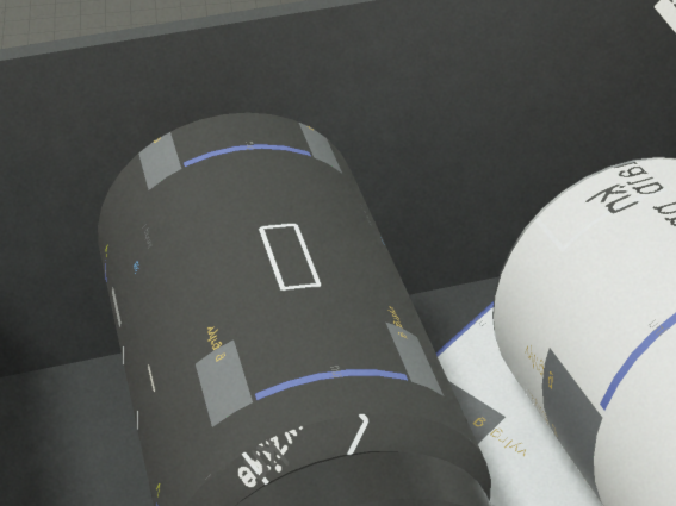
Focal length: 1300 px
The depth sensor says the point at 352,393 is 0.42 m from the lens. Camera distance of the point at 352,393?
0.42 m
